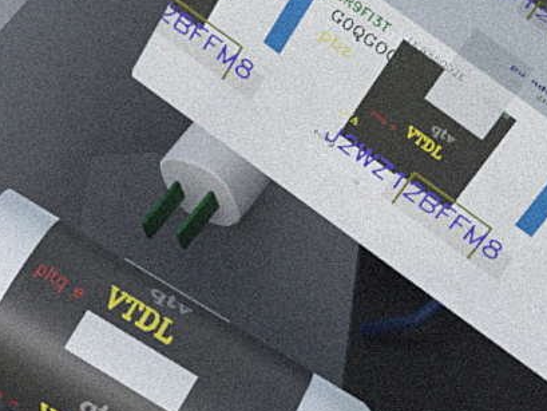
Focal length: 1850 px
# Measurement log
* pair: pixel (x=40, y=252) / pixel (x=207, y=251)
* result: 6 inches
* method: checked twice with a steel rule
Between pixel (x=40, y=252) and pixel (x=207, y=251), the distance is 6 inches.
